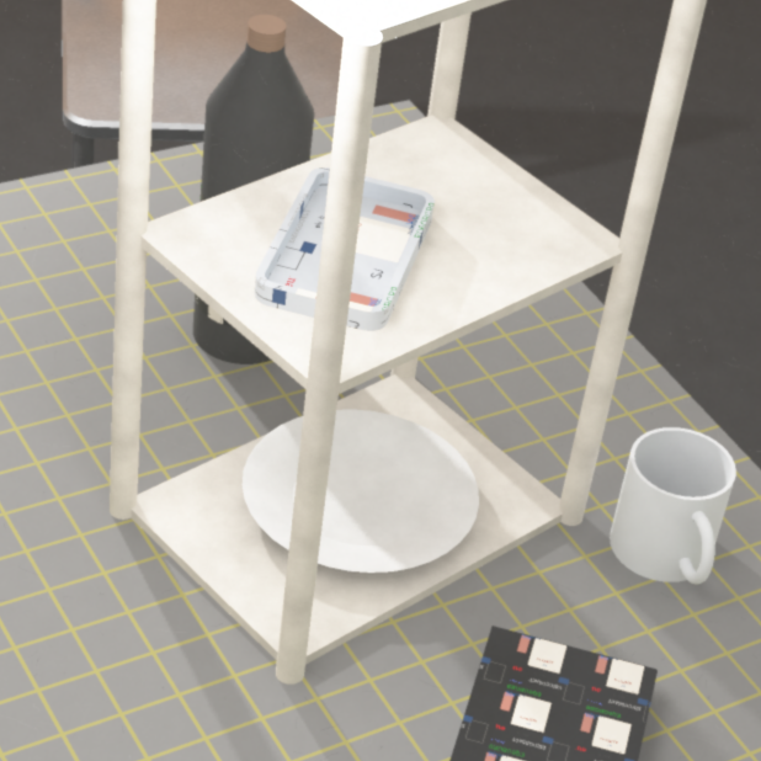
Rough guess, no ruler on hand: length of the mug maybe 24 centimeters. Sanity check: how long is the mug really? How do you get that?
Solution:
Depth ≈ 163.5 cm
Endpoints: (653, 579), (691, 430)
Span in pixels = √((691 − 653)² + (579 − 430)²) = 154 px
Focal length ≈ 2030 px
Actual span = depth × span in pixels / focal length = 163.5 × 154 / 2030 = 12.4 cm
